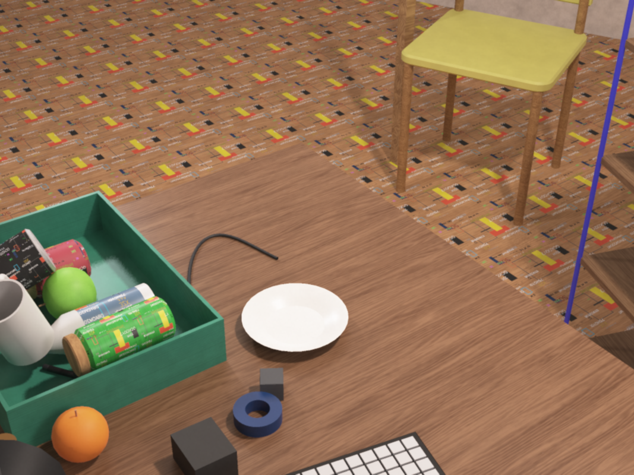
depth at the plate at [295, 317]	1.355 m
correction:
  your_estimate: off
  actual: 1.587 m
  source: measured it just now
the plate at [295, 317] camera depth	1.587 m
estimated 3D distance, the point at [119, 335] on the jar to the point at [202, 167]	2.163 m
